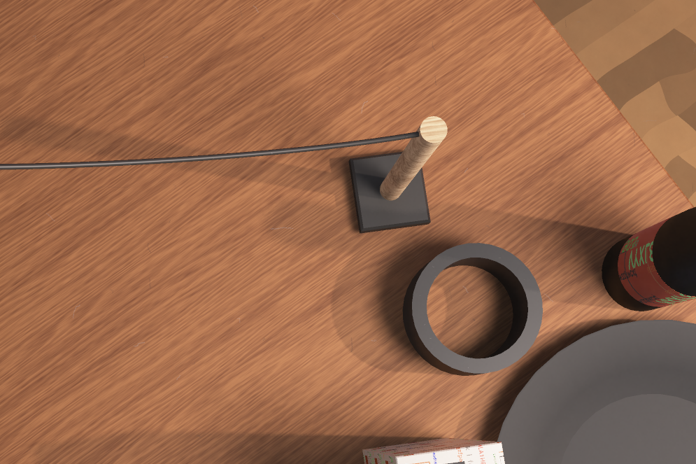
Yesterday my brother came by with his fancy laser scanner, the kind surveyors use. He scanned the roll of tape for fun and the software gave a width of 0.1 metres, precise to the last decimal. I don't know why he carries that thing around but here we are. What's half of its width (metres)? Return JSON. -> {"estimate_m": 0.05}
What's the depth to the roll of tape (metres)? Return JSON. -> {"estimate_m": 0.898}
